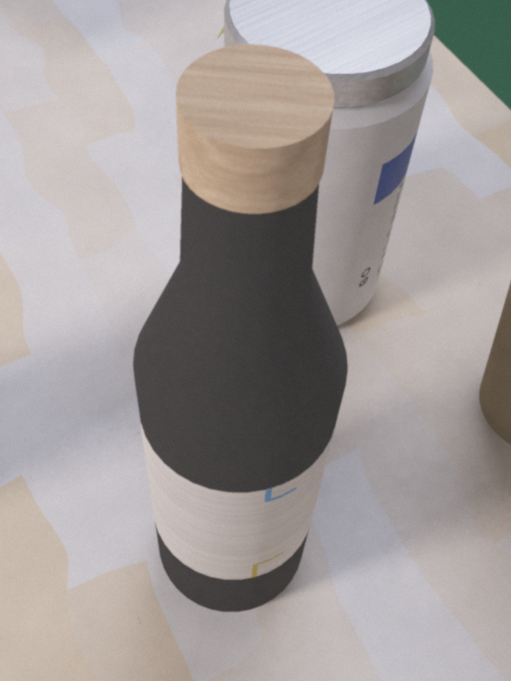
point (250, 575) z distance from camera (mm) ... 296
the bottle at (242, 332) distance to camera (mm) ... 193
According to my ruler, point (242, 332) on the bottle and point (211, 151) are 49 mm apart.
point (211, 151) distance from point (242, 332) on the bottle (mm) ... 49
